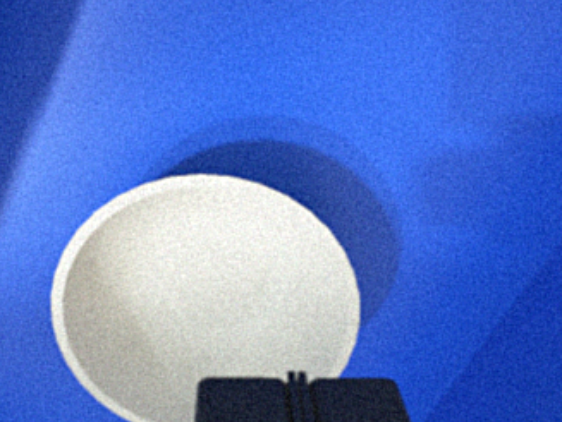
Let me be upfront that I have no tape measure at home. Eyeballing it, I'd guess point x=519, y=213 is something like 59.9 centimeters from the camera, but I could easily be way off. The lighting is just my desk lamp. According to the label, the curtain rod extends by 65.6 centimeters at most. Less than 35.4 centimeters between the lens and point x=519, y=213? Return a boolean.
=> True
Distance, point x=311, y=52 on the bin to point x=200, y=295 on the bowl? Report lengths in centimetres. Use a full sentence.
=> A straight line from point x=311, y=52 on the bin to point x=200, y=295 on the bowl would be 8.2 centimeters long.
